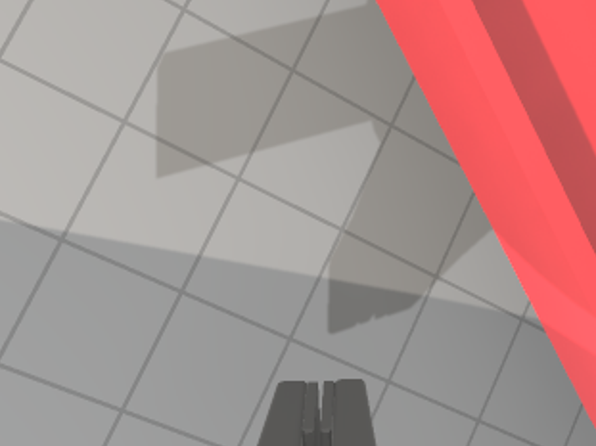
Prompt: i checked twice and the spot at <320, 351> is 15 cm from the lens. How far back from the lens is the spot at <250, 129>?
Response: Depth: 14.2 cm.

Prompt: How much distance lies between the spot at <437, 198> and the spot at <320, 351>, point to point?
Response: Straight line: 3.6 cm.

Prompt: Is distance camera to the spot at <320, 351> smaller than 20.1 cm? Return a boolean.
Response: True

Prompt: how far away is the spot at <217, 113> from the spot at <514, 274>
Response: I get 6.7 cm.

